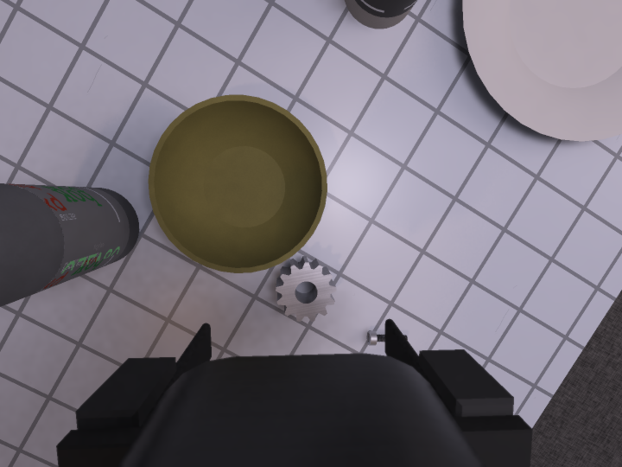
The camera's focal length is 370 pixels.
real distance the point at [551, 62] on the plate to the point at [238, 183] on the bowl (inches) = 8.4
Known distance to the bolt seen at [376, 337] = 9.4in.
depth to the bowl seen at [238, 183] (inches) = 8.9
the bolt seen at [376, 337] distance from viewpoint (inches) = 9.4
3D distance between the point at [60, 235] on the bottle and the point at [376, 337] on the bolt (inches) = 7.2
